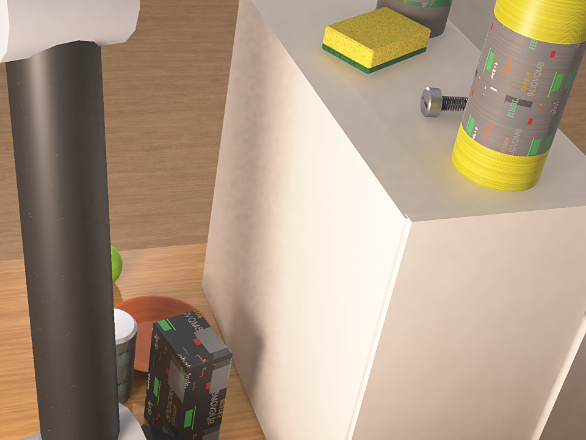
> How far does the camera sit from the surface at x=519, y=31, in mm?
Around 867mm
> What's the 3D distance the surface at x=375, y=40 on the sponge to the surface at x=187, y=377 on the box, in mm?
Around 438mm
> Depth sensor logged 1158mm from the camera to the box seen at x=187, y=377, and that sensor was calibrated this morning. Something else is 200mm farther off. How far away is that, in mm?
1358mm
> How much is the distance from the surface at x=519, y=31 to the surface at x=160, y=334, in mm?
Around 562mm
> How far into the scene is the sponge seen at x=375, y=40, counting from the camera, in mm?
Around 1111mm
